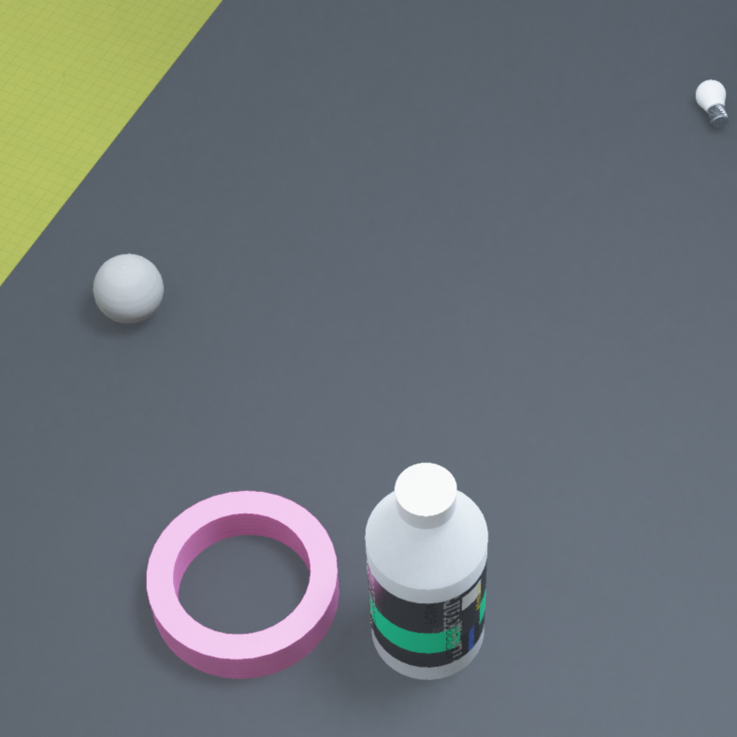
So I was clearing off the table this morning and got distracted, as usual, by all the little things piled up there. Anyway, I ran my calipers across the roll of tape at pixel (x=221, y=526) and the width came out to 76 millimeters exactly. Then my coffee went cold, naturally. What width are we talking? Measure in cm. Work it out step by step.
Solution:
Physical size ≈ 7.6 cm (as stated)
So the width is 7.6 cm.
